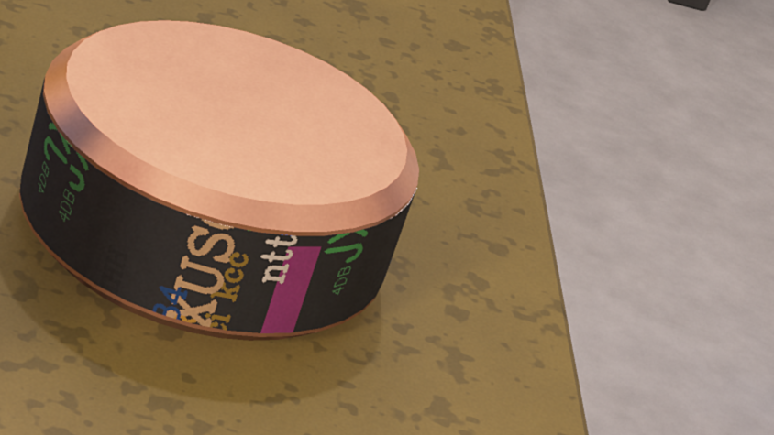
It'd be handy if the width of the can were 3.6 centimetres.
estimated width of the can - 8.2 centimetres
